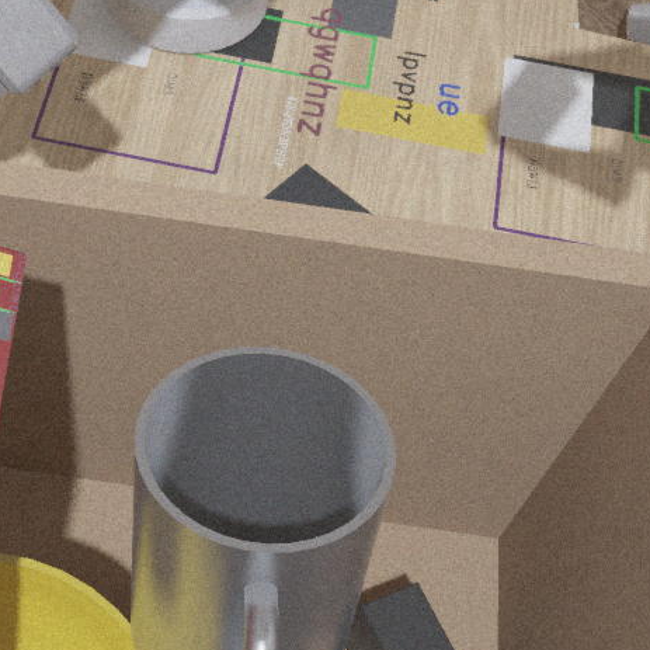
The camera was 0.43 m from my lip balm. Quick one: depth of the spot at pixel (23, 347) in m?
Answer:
0.49
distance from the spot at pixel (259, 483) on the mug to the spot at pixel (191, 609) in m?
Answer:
0.08
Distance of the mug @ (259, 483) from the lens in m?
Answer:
0.45
